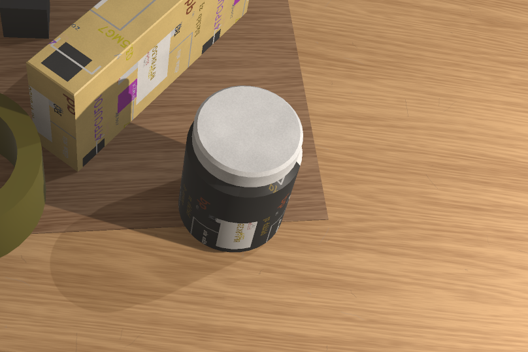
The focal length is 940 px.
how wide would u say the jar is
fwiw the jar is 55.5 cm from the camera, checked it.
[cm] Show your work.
Depth = 55.5 cm (your figure)
Edge pixels: (183, 161), (296, 177)
Size in the image = sqrt((296 - 183)^2 + (177 - 161)^2) = 114 px
True size = depth * size in the image / focal length = 55.5 * 114 / 940 = 6.7 cm
